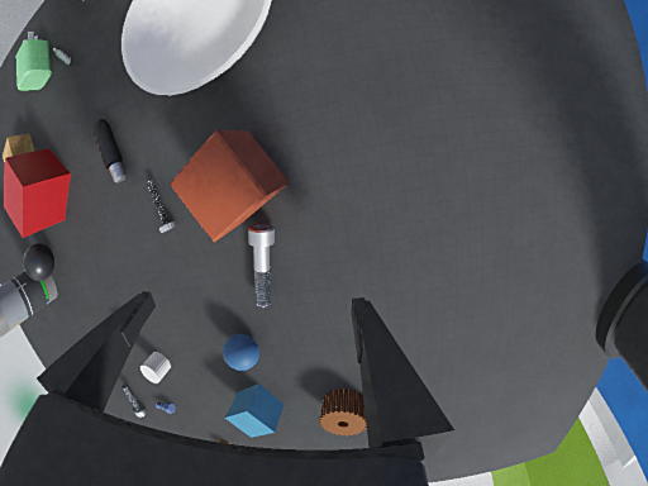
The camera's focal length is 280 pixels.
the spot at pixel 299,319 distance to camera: 18.6 cm.
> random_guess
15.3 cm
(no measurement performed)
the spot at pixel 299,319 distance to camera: 18.6 cm.
